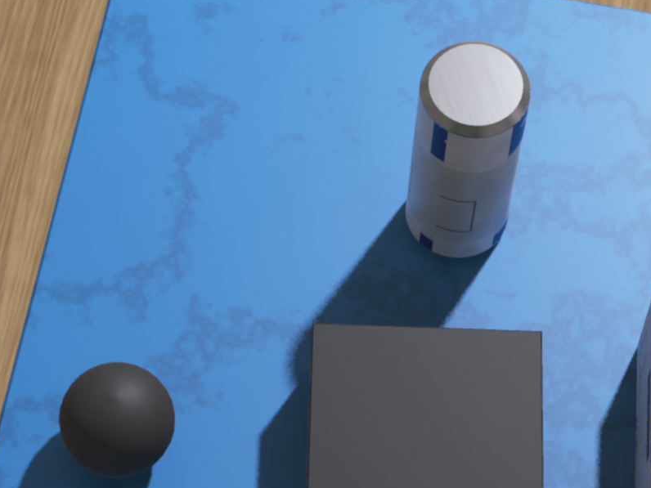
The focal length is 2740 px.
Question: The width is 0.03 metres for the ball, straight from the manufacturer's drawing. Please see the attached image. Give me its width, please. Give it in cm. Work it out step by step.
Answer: True size ≈ 3.0 cm (from the question)
So the width is 3.0 cm.
